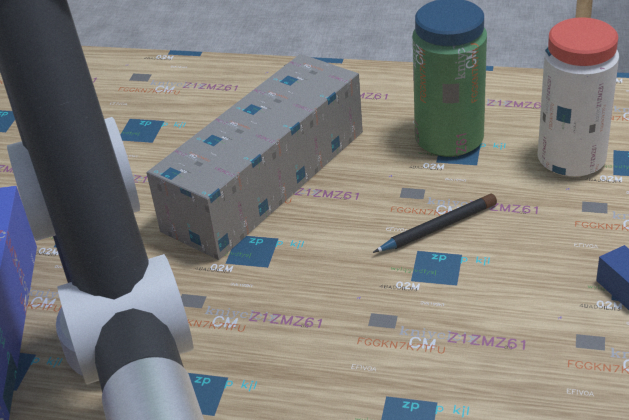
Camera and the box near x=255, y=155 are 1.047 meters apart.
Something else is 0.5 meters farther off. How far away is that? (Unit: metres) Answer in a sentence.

That comes to 1.547 meters.

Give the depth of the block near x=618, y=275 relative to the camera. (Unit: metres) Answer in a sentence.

The z-distance from the camera to the block near x=618, y=275 is 0.952 meters.

